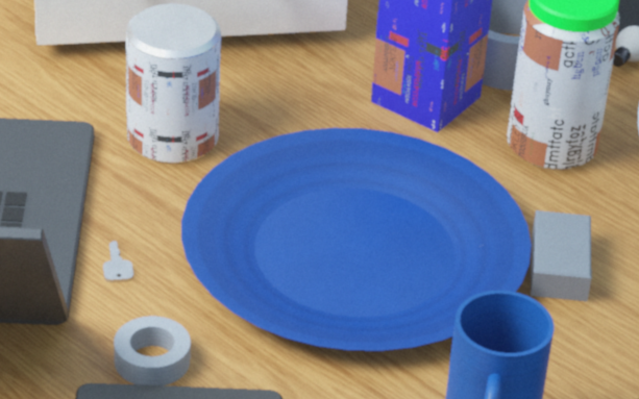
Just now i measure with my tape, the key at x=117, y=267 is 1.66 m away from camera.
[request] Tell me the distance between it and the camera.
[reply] 1.66 m
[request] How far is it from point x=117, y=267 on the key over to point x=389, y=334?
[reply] approximately 0.22 m
